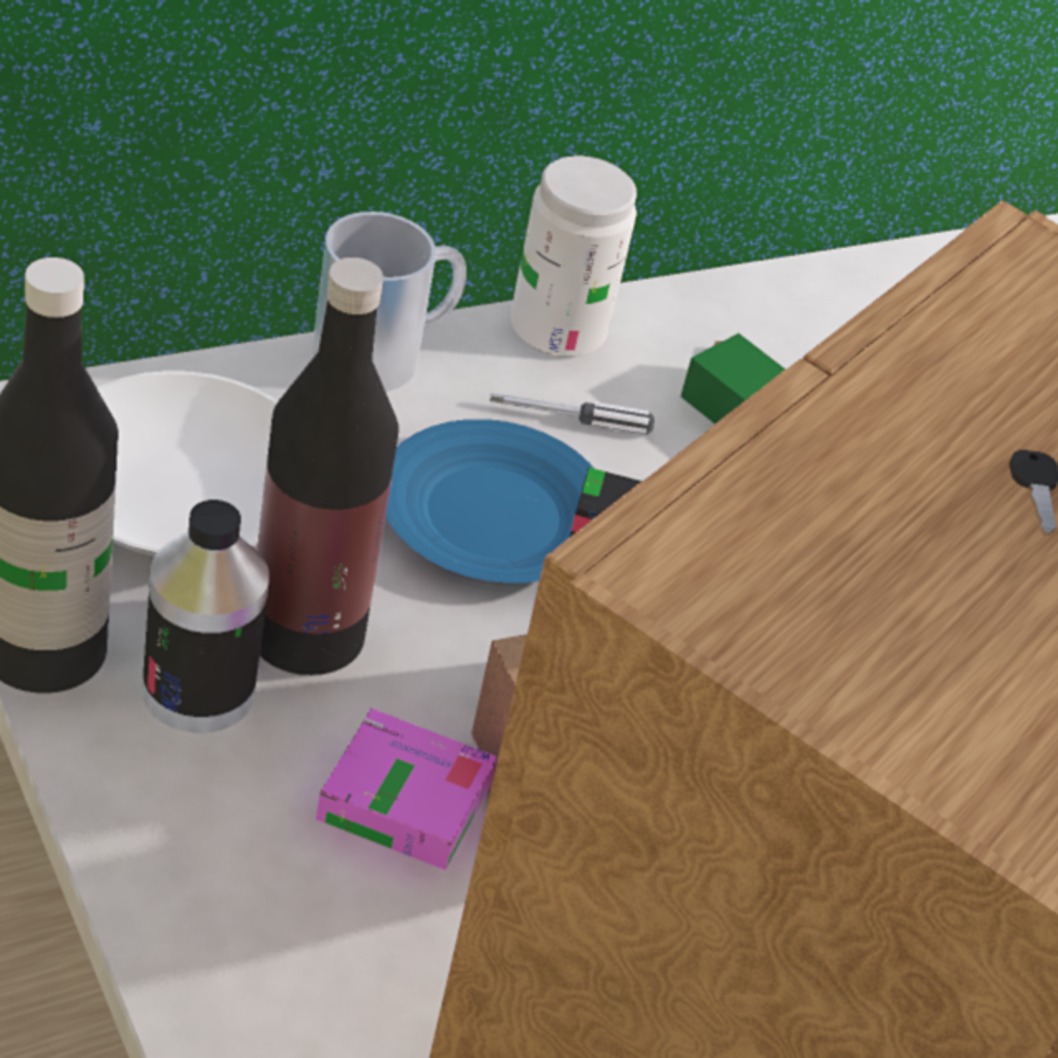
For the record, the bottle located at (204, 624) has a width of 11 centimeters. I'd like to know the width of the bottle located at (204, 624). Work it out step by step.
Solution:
Physical span: about 11.0 cm, as given
So the width is 11.0 cm.
